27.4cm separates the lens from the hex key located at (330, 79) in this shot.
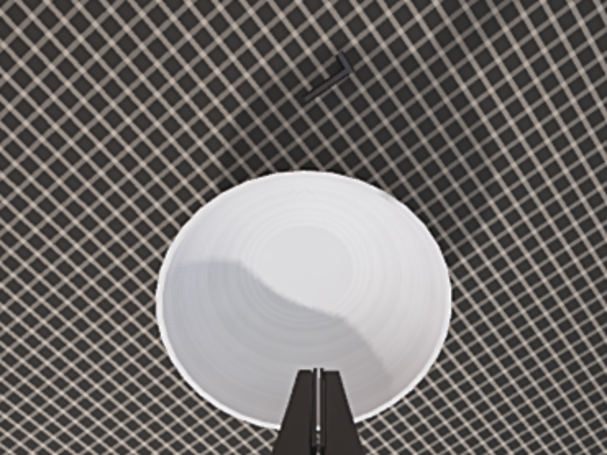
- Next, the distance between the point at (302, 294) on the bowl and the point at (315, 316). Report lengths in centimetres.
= 2.3
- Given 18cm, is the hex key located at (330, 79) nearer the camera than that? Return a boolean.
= false
